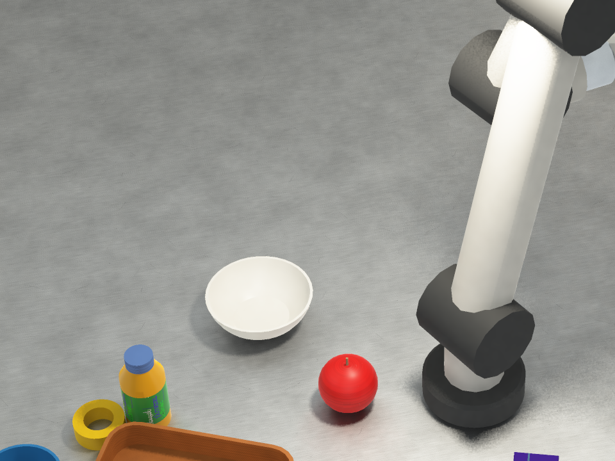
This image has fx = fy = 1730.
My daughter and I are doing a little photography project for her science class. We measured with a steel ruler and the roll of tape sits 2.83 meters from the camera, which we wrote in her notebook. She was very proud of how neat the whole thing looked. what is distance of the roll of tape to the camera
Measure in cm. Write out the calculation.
Distance from the camera = 283.0 cm (from the question)
There's nothing to calculate: the depth is 283.0 cm.
